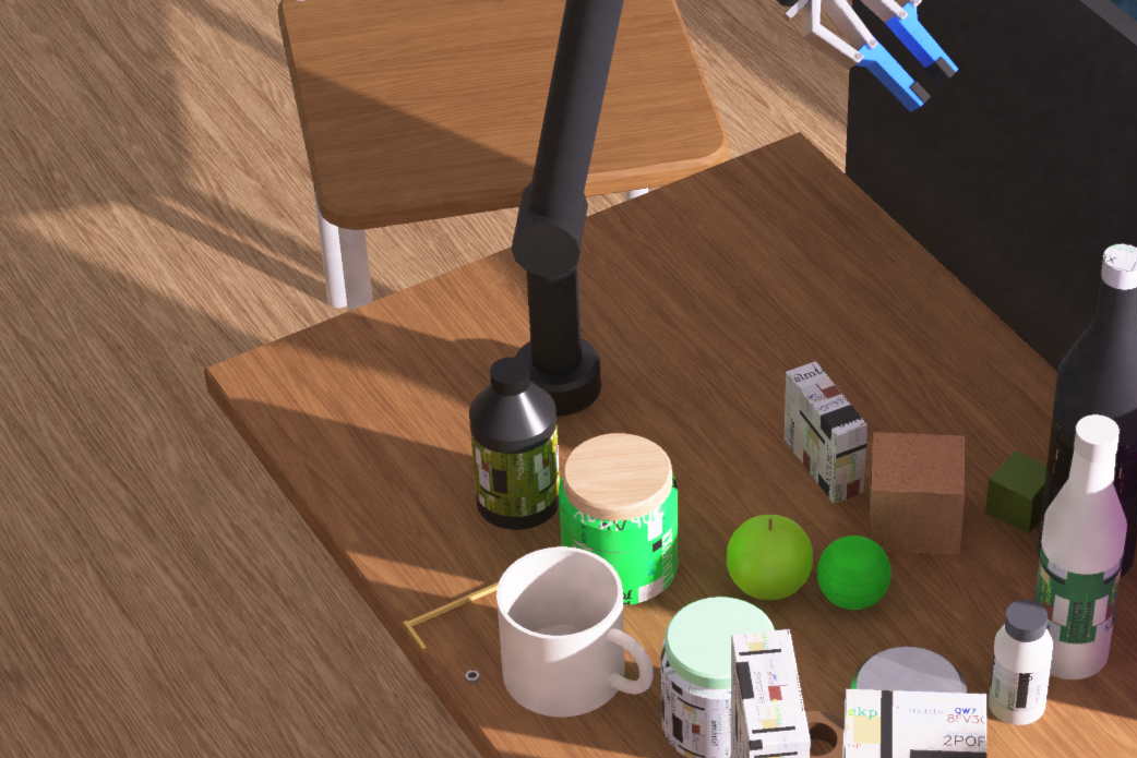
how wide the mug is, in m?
About 0.1 m.

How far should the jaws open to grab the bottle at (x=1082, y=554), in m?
About 0.06 m.

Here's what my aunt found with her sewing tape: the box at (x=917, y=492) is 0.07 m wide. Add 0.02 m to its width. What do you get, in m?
0.09 m.

